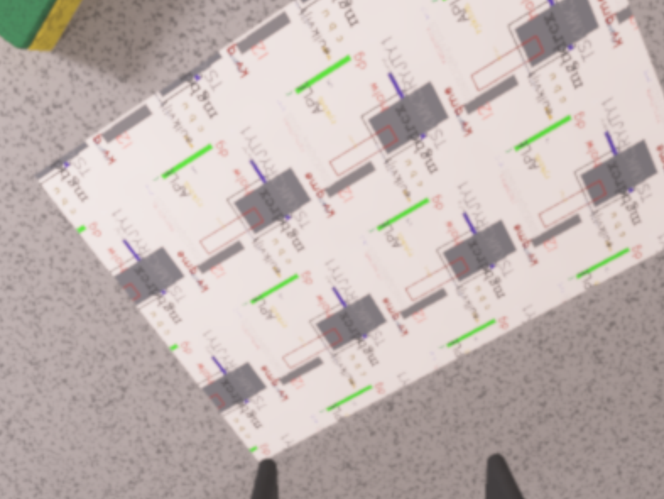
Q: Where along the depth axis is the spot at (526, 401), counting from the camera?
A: Approximately 33.9 cm.
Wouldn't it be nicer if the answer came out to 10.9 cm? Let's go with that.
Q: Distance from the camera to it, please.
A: Approximately 33.9 cm.
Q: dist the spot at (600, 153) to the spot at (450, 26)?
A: Approximately 10.3 cm.
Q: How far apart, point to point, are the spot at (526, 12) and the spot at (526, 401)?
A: Approximately 21.7 cm.
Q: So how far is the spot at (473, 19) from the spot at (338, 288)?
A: Approximately 15.3 cm.
